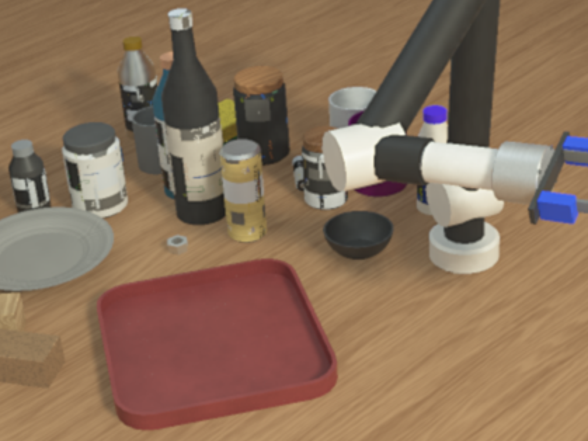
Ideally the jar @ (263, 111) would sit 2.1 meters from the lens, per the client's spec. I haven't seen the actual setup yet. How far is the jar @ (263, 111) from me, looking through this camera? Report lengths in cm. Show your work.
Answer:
True size ≈ 7.4 cm
Edge pixels: (236, 117), (286, 113)
Apparent size = √((286 - 236)² + (117 - 113)²) = 50 px
Focal length ≈ 1170 px
Distance = focal length · true size / apparent size = 1170 · 7.4 / 50 = 173.2 cm
